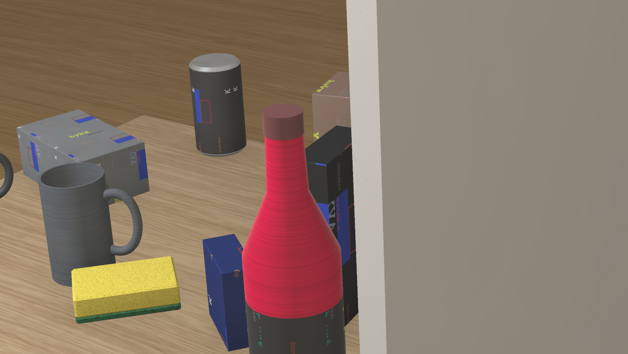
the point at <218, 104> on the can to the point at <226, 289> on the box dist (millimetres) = 480
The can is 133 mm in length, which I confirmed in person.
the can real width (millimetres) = 65
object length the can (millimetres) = 133
